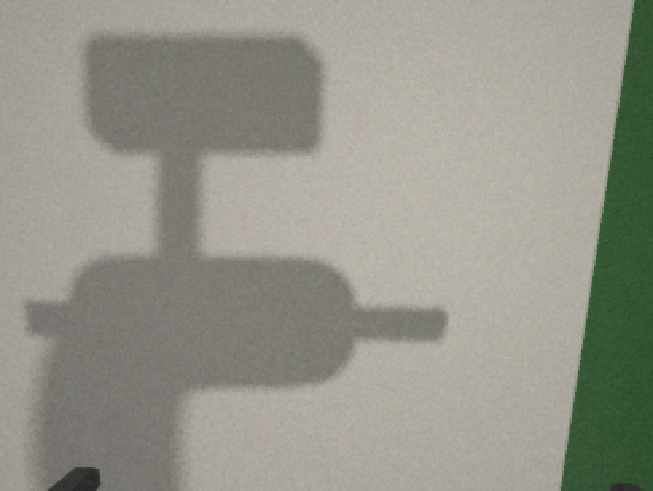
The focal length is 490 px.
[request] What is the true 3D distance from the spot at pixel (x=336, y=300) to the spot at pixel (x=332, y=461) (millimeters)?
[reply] 73 mm.
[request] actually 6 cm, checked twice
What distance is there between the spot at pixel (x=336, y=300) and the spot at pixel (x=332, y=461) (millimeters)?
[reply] 60 mm.
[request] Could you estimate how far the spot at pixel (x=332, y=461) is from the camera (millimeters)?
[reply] 177 mm.
